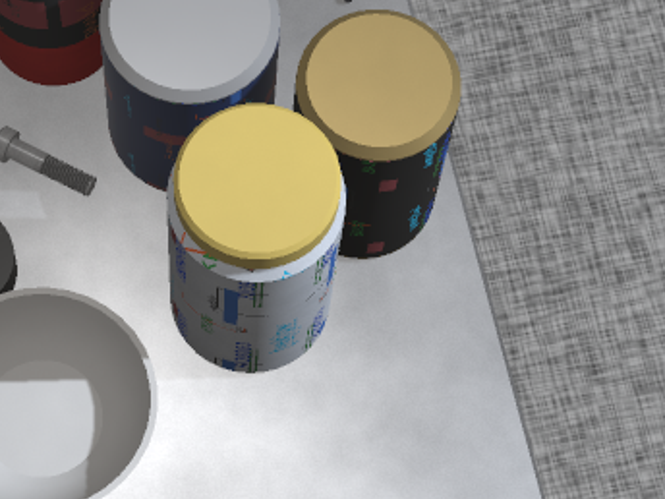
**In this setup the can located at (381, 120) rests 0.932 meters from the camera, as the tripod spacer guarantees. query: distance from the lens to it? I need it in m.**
0.932 m

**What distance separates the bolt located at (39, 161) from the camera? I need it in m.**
About 1.036 m

